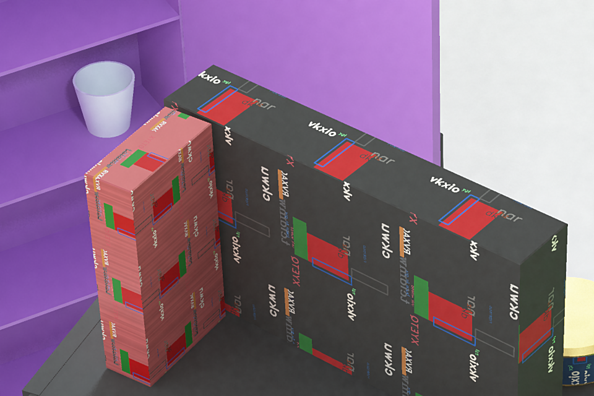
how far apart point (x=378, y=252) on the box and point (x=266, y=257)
0.12m
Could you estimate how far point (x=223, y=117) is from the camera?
1.71m
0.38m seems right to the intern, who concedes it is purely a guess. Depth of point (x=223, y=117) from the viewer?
1.71m
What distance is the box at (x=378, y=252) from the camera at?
1.66m
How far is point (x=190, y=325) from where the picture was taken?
1.77m
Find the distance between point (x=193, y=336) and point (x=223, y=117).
0.17m
